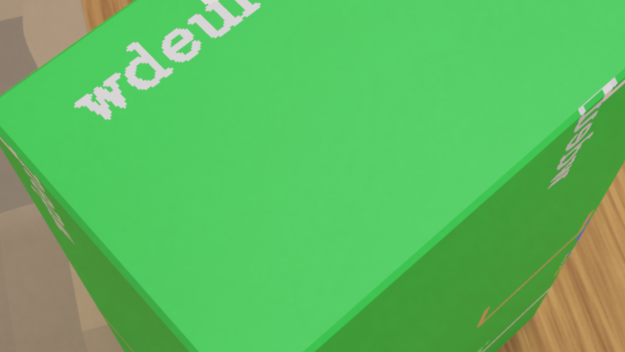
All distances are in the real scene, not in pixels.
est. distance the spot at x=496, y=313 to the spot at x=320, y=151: 10.5 cm.
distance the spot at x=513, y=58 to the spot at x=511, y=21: 0.6 cm.
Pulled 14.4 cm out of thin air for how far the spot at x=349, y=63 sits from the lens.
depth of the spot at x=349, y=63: 15 cm.
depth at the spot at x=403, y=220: 14 cm.
